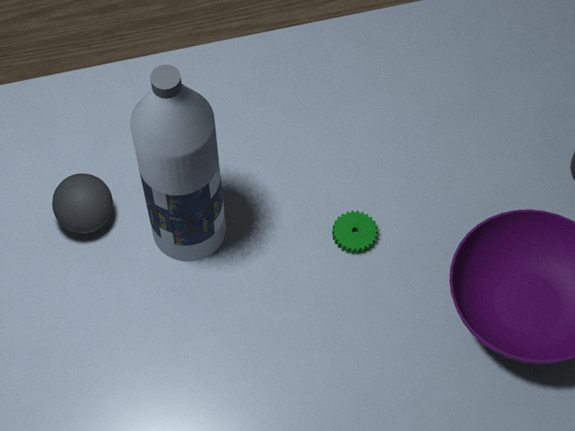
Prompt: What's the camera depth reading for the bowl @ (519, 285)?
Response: Maybe 1.44 metres.

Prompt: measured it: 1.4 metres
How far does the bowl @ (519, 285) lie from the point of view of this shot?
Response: The camera is 1.4 metres from the bowl @ (519, 285).

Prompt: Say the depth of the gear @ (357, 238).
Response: The depth is 1.42 metres.

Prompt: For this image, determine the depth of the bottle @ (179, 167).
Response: 1.24 metres.

